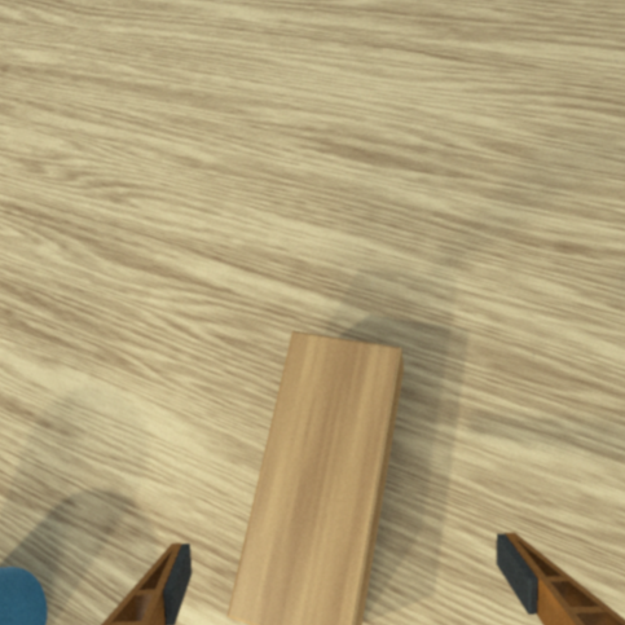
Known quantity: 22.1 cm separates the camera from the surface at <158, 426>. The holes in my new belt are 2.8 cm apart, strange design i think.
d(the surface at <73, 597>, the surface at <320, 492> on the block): 12.8 cm.
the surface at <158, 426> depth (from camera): 22.1 cm.
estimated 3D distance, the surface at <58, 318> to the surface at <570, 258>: 24.3 cm.
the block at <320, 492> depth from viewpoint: 16.2 cm.
